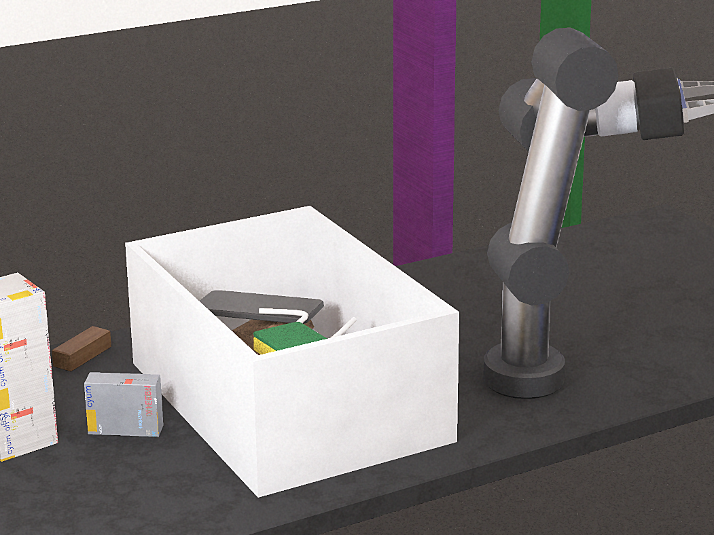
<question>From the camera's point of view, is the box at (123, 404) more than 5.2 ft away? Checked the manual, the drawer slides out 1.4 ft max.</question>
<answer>yes</answer>
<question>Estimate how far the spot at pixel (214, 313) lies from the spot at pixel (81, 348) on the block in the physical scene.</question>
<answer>approx 0.6 ft</answer>
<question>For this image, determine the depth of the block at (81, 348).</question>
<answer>The camera is 7.3 ft from the block at (81, 348).</answer>
